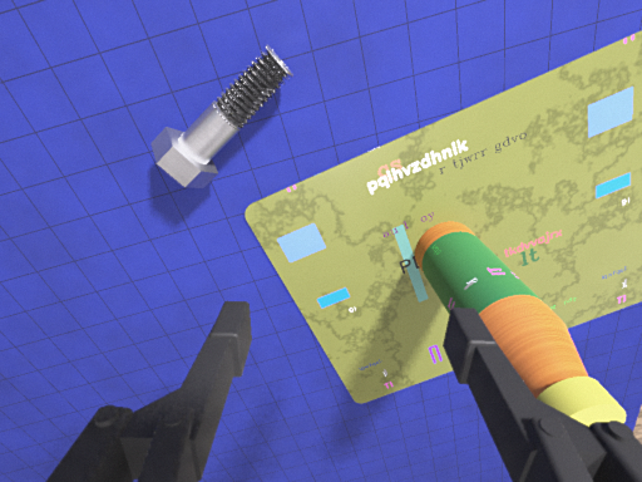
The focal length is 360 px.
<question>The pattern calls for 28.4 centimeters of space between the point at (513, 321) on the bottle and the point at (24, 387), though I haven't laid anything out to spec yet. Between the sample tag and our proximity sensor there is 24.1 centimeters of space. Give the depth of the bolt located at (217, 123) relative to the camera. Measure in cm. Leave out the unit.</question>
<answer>18.6</answer>
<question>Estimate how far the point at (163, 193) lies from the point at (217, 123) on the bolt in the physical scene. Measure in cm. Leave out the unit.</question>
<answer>6.9</answer>
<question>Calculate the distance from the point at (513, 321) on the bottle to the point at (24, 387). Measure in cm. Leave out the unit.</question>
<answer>36.2</answer>
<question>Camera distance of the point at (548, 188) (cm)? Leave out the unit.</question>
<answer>25.3</answer>
